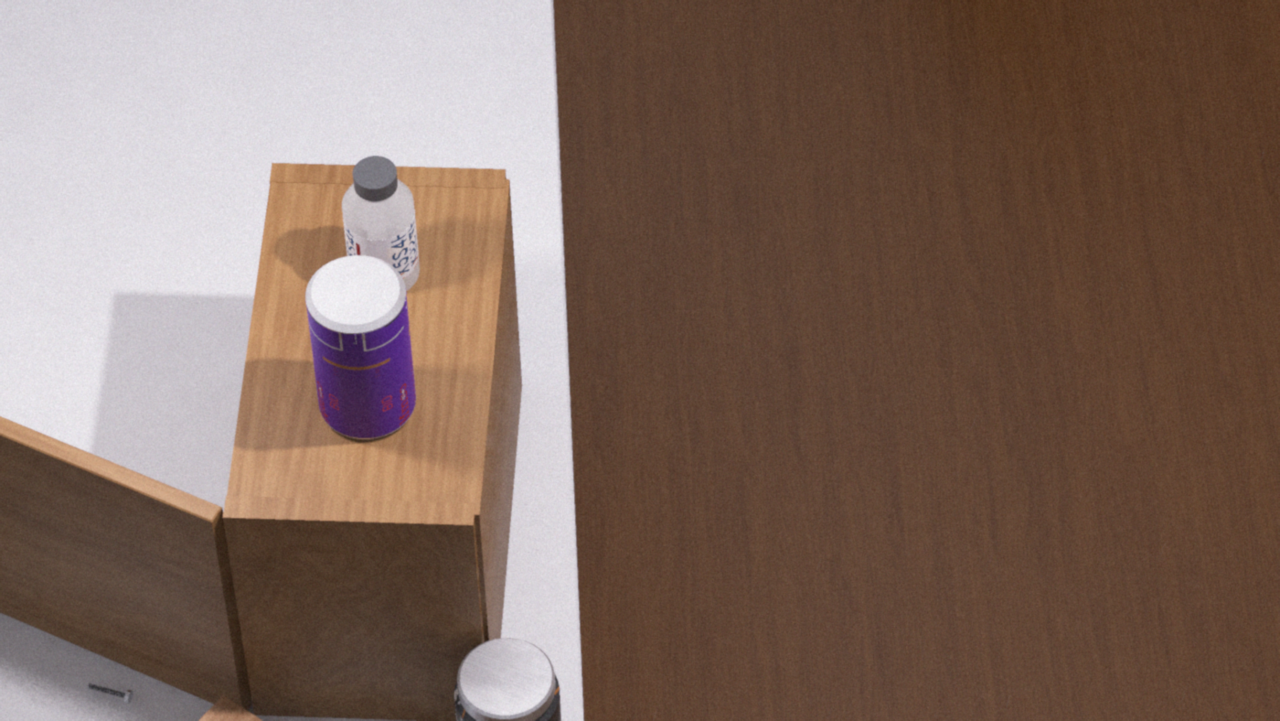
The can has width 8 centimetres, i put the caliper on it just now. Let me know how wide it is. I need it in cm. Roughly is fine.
8 centimetres.
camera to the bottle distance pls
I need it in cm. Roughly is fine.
~351 centimetres.
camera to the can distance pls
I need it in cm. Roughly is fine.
~339 centimetres.
